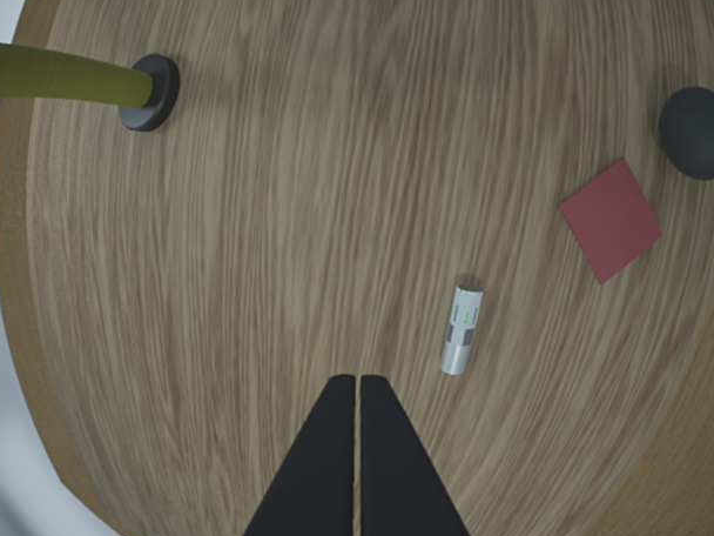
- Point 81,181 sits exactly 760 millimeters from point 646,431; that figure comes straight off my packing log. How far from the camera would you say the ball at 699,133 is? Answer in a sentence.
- The distance between the lens and the ball at 699,133 is 134 millimeters.
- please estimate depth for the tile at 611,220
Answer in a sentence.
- Measured from the camera, the tile at 611,220 is 215 millimeters away.
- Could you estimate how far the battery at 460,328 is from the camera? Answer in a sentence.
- The range from the camera to the battery at 460,328 is 248 millimeters.
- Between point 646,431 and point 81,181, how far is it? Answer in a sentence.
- The segment joining point 81,181 and point 646,431 has a length of 760 millimeters.
